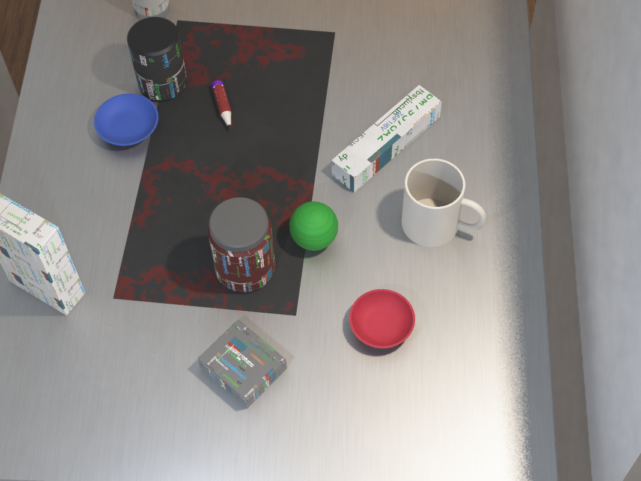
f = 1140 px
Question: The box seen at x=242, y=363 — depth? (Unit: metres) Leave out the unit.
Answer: 1.45

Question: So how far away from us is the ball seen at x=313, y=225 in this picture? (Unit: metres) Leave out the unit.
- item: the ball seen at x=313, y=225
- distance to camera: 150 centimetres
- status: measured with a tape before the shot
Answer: 1.5

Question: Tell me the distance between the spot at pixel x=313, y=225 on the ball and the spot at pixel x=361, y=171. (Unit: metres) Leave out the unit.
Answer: 0.12

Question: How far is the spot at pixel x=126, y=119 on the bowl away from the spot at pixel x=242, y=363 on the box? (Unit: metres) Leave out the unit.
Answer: 0.44

